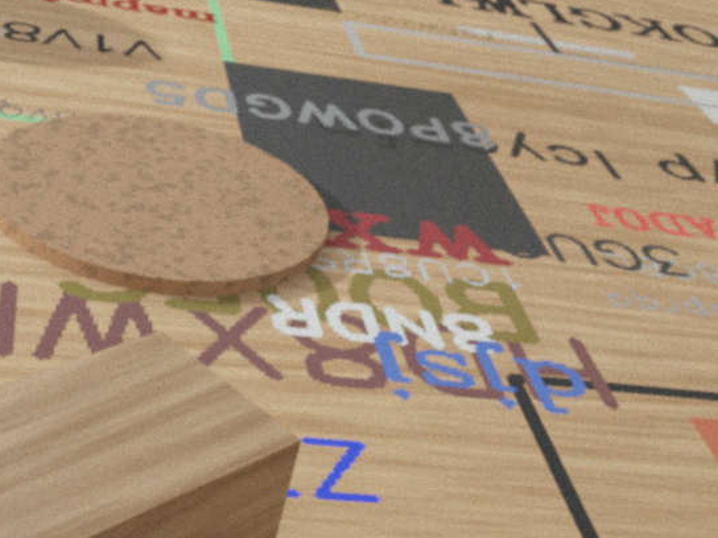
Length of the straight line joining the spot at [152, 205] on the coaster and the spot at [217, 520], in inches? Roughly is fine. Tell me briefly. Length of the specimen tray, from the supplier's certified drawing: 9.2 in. From the spot at [152, 205] on the coaster to the spot at [217, 520] it is 6 in.
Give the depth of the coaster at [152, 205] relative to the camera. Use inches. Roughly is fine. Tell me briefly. The depth of the coaster at [152, 205] is 13 in.
